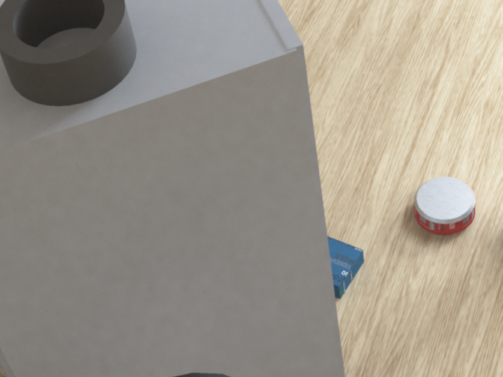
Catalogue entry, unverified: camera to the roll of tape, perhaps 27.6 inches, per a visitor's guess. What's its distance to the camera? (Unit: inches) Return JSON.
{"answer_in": 38.4}

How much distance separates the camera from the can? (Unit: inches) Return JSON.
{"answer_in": 68}

